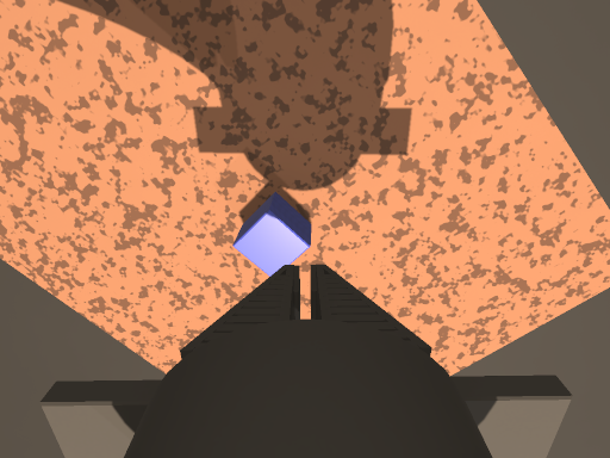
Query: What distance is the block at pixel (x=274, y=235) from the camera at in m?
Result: 0.177 meters
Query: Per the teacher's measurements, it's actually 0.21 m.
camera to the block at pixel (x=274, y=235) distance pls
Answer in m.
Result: 0.21 meters
